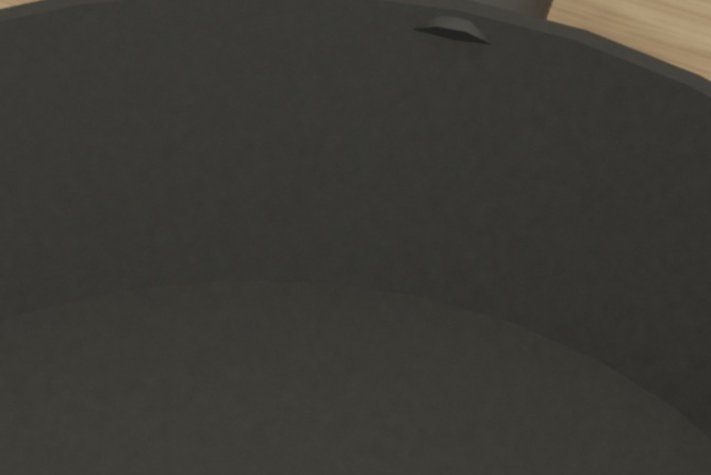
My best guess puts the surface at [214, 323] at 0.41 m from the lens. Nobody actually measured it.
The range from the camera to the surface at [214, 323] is 0.67 m.
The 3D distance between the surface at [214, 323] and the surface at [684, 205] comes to 0.08 m.
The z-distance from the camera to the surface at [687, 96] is 0.64 m.
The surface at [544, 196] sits 0.66 m from the camera.
